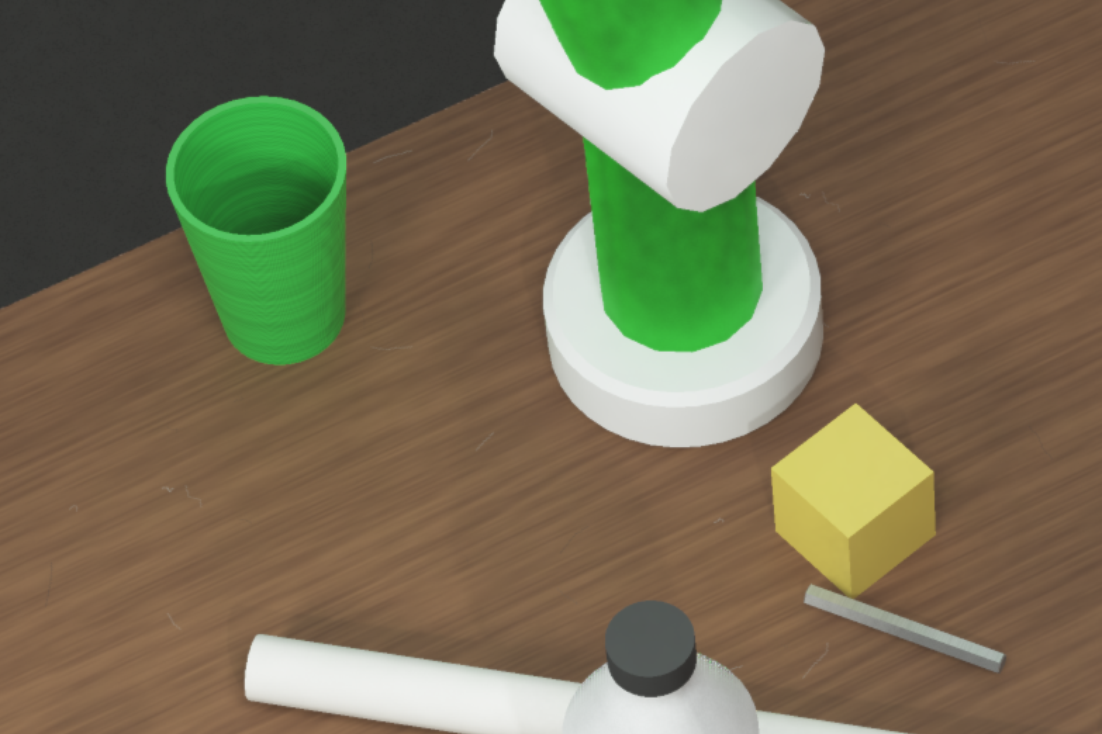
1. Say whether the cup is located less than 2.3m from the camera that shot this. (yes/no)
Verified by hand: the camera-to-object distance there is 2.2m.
Yes
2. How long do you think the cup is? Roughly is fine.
About 0.1m
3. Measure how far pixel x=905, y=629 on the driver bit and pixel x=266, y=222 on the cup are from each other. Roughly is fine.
About 0.3m
